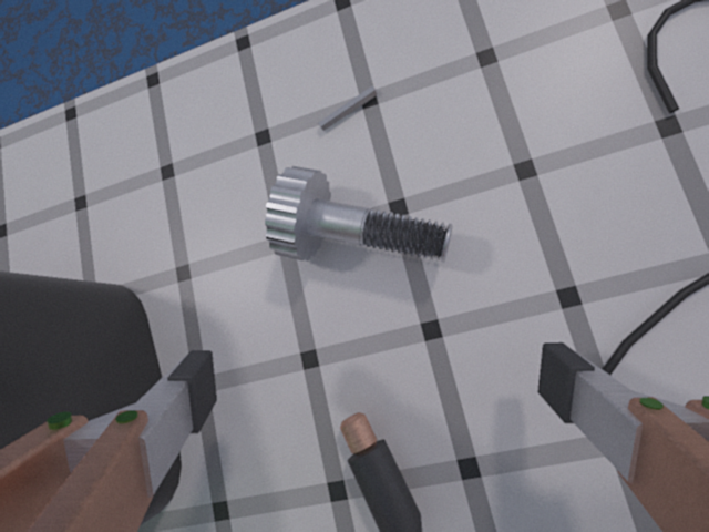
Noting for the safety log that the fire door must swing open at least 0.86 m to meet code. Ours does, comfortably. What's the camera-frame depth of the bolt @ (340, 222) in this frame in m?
0.156 m
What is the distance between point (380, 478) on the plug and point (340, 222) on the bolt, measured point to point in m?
0.098 m
